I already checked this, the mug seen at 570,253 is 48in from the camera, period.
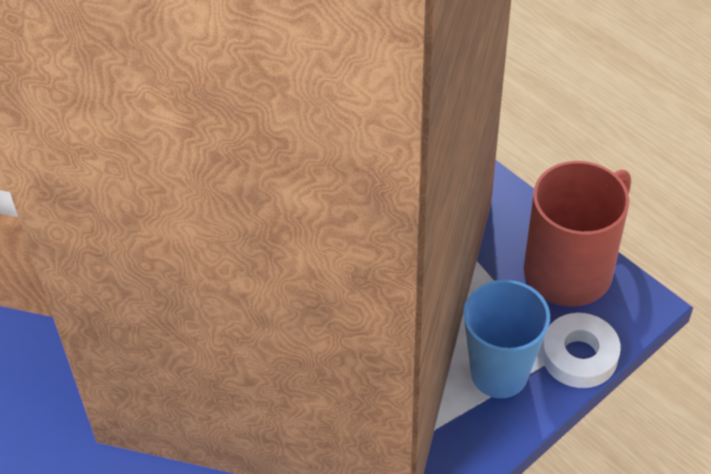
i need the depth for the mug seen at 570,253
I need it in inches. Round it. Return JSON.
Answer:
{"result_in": 48}
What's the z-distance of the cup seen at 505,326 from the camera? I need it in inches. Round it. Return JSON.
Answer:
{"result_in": 48}
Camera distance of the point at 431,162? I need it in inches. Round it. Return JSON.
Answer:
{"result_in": 32}
